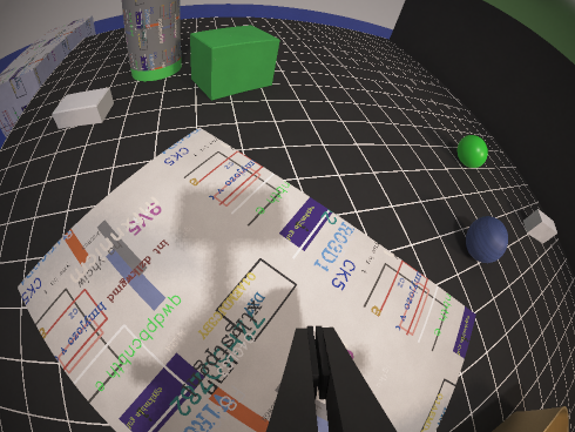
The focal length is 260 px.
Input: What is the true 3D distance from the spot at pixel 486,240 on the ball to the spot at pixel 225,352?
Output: 21.3 centimeters
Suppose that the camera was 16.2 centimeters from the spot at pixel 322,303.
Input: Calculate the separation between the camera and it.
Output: 16.2 centimeters
